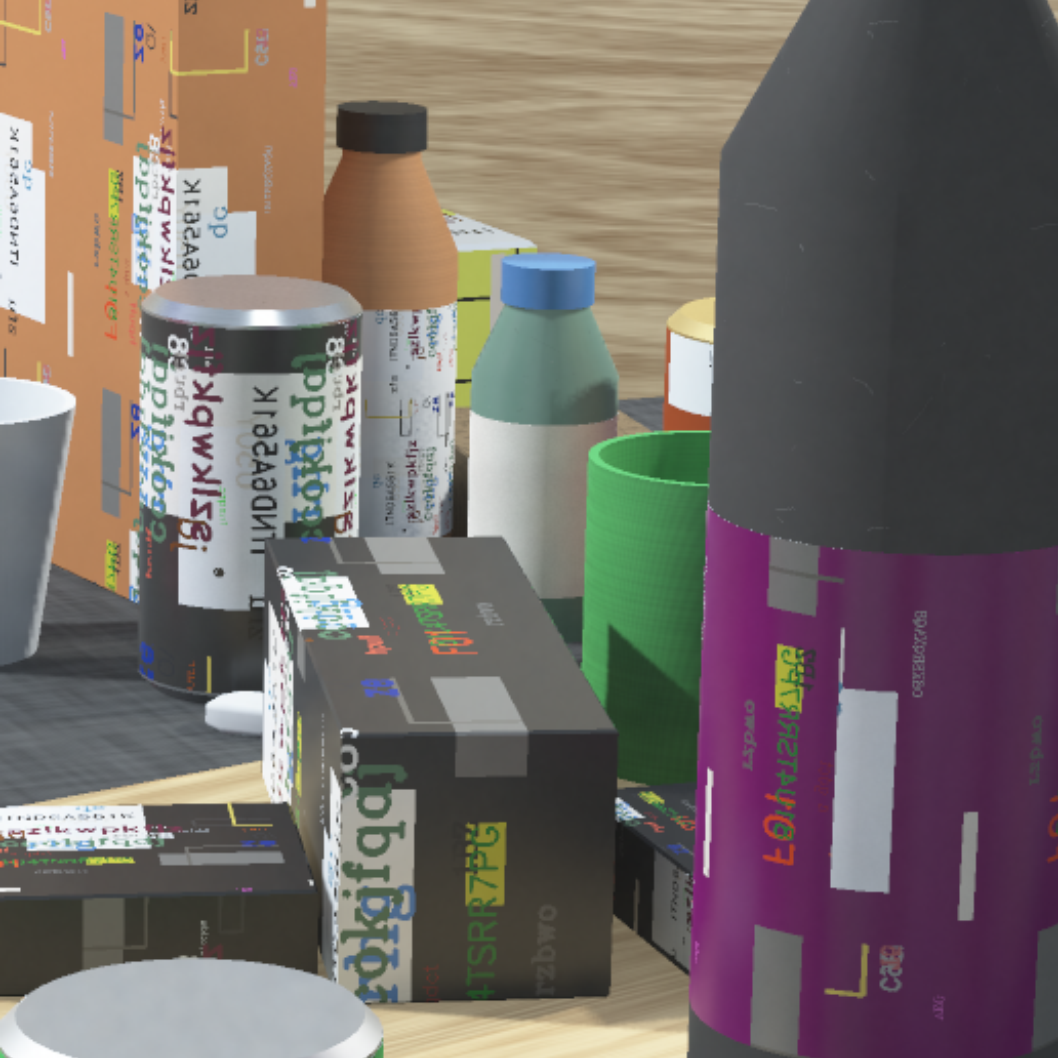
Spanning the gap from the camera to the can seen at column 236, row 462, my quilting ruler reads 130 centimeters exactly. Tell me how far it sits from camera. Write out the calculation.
Depth = 130.0 cm (your figure)
No estimate is needed, so the answer is 130.0 cm.
